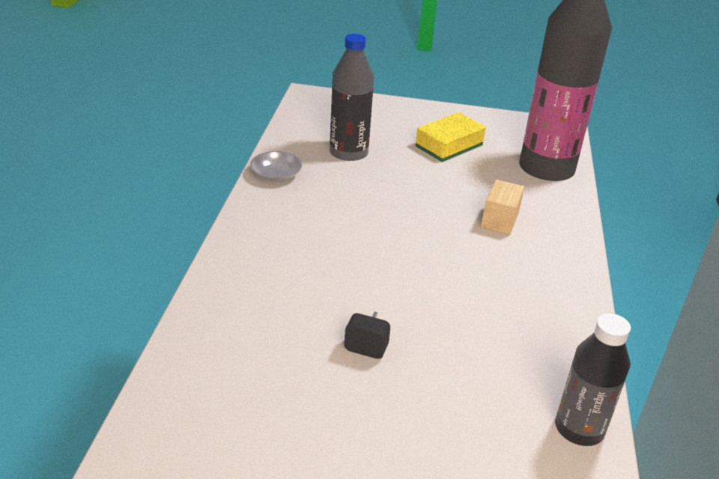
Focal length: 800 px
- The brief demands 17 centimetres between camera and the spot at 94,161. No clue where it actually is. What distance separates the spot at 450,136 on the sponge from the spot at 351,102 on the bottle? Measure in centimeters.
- 17.2 centimeters
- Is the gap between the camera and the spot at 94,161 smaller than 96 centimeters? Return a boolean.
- false
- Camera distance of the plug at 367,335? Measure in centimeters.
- 86.7 centimeters
